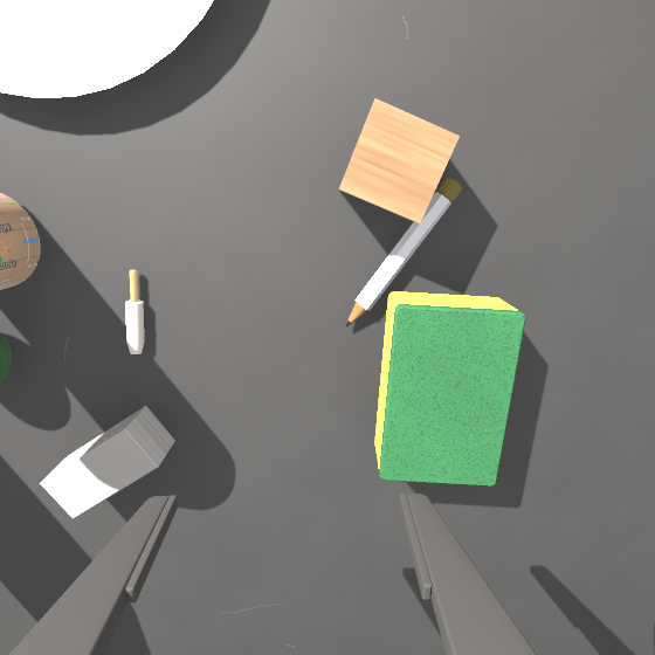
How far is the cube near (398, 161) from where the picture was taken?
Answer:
20.3 centimeters.
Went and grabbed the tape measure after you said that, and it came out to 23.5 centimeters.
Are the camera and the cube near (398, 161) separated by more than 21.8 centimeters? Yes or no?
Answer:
Yes.
